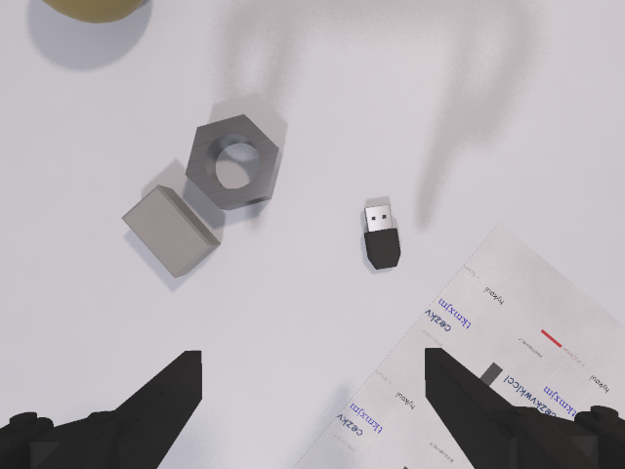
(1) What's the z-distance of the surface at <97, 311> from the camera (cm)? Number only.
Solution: 21.1
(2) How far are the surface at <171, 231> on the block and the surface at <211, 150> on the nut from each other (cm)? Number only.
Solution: 4.2
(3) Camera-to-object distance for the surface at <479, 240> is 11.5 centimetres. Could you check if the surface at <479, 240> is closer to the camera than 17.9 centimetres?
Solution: Yes.
